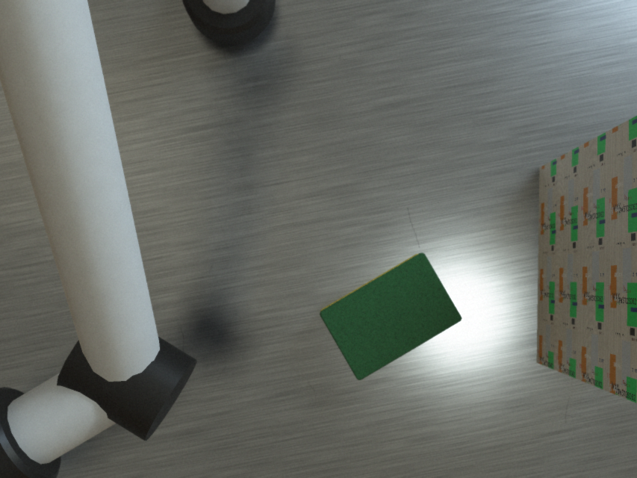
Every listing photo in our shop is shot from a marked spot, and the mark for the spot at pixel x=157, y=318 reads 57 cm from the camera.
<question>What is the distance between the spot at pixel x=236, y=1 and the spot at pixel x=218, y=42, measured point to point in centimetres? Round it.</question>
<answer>5</answer>
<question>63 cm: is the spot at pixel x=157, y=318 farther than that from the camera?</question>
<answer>no</answer>
